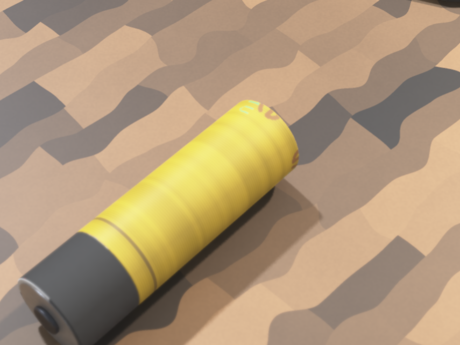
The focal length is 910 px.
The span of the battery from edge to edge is 0.02 m.
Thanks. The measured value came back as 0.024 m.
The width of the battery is 0.024 m.
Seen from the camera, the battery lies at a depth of 0.232 m.
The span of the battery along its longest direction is 0.085 m.
